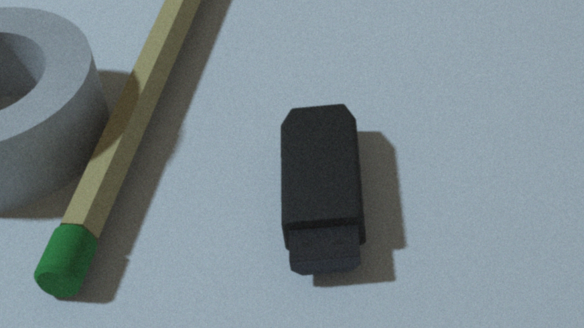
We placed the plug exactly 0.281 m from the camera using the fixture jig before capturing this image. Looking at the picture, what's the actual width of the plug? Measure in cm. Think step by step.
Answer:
Depth = 28.1 cm, as given
Edges: (281, 192), (361, 186)
Size in the image = sqrt((361 - 281)**2 + (192 - 186)**2) = 80 px
Focal length ~ 1180 px
Real size = depth * size in the image / focal length = 28.1 * 80 / 1180 = 1.9 cm
